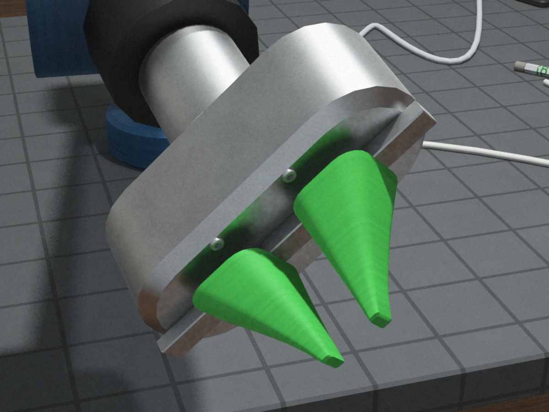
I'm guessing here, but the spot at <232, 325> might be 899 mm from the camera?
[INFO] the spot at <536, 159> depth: 808 mm
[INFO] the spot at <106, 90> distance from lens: 954 mm
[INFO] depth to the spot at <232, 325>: 378 mm
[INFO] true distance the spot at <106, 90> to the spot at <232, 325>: 612 mm
